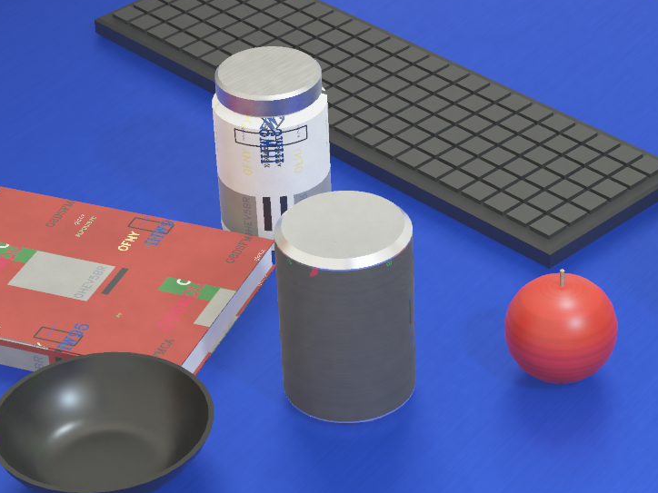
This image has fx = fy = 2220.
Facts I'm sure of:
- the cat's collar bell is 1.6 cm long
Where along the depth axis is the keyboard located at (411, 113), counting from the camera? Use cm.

About 145.8 cm from the camera.

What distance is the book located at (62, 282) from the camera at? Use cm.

About 130.7 cm from the camera.

